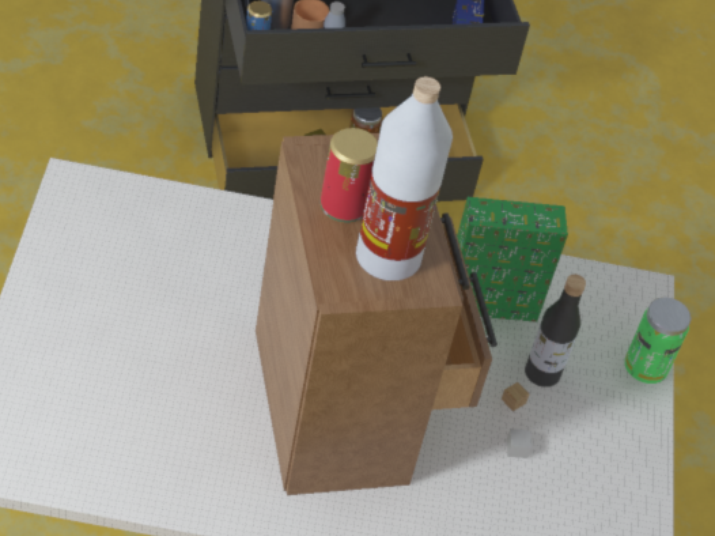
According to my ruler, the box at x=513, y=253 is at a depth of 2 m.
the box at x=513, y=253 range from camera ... 2 m
